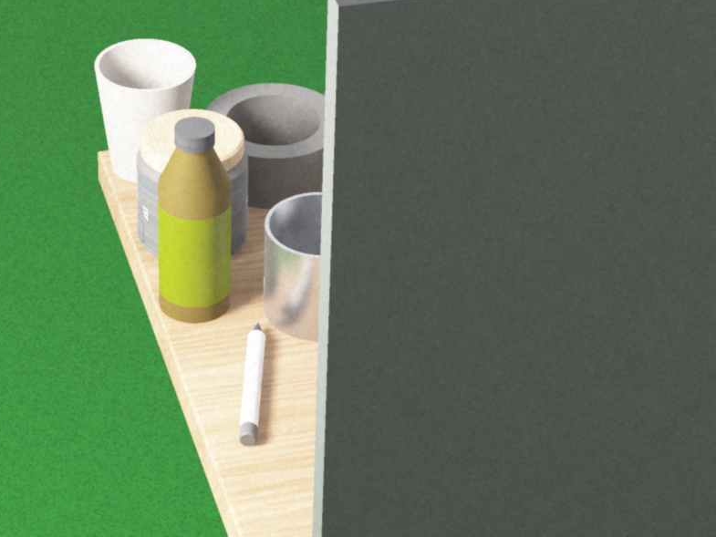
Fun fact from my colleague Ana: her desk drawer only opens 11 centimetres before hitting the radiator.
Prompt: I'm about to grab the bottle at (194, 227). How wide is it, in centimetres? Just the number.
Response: 5

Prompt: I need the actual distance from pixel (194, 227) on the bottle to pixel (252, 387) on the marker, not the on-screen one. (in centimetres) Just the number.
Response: 13

